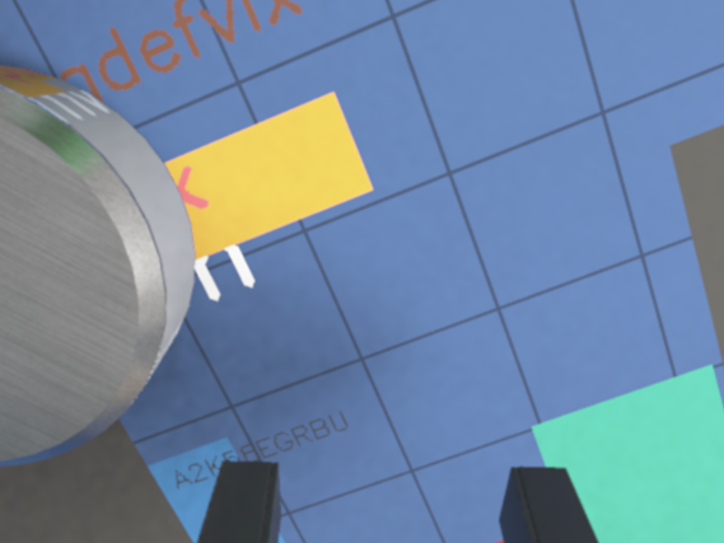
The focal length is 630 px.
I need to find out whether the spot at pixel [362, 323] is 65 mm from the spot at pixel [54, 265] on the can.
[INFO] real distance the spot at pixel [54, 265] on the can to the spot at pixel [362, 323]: 75 mm
